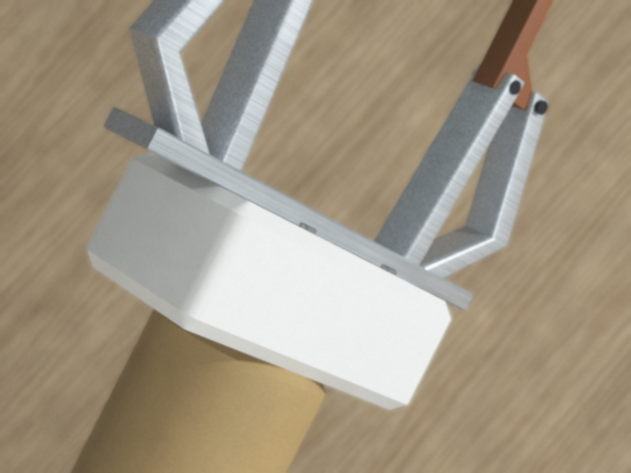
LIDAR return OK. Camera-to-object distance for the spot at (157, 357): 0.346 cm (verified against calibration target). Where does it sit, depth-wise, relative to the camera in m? Roughly 0.346 m. The 0.346 cm figure must have the wrong number or unit.
